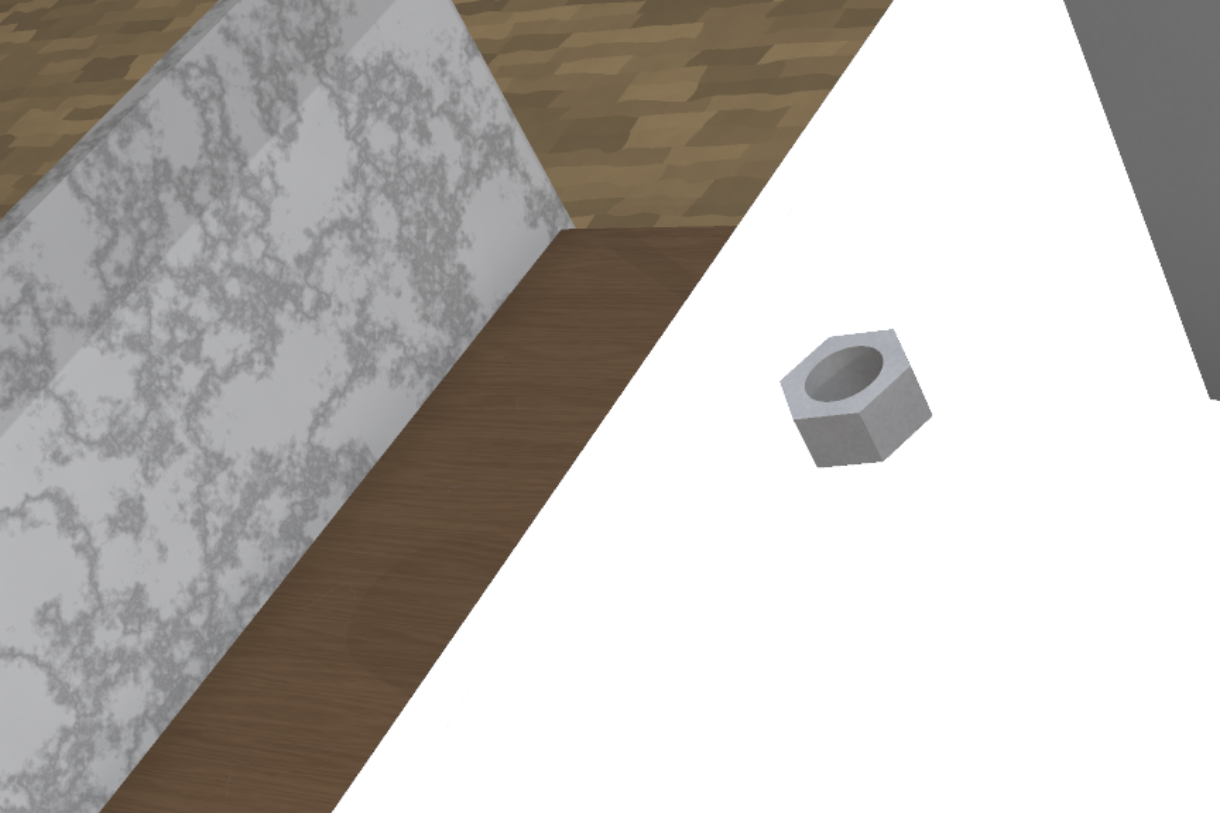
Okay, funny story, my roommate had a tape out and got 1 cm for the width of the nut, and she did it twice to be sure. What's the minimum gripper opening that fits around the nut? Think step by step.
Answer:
Physical size = 1.0 cm (from the question)
There's nothing to calculate: the width is 1.0 cm.
